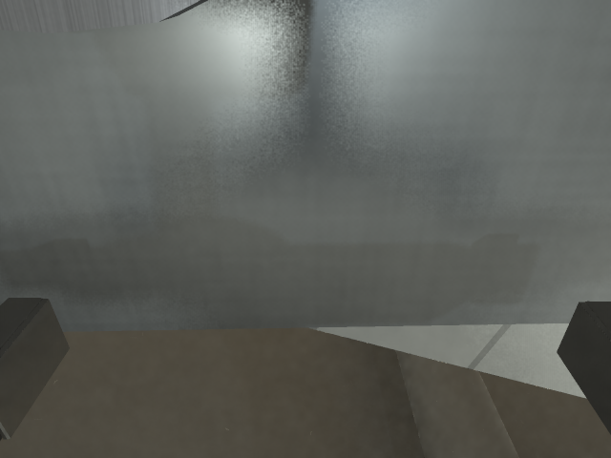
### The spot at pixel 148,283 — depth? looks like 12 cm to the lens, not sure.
Approximately 12.2 cm.

